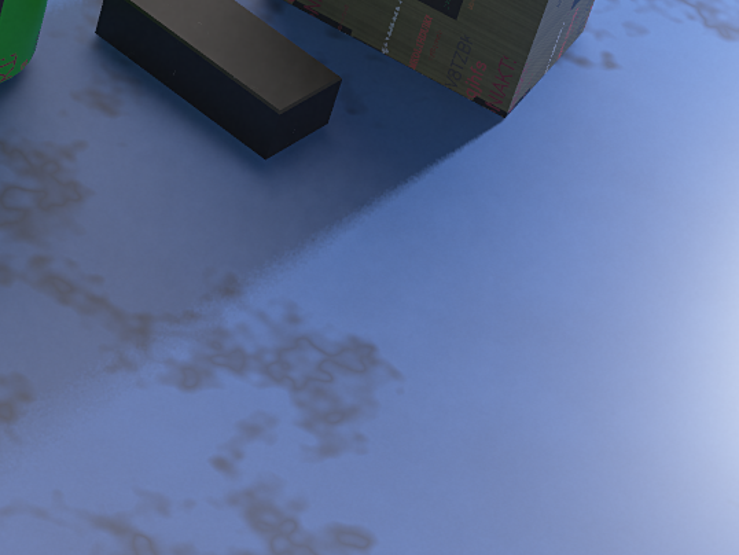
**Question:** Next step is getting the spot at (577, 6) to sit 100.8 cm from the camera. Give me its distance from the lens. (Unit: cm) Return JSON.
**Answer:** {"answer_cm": 114.4}

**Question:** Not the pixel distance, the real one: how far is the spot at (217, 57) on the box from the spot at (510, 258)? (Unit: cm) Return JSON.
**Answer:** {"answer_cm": 11.2}

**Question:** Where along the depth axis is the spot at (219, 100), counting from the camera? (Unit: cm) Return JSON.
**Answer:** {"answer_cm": 108.2}

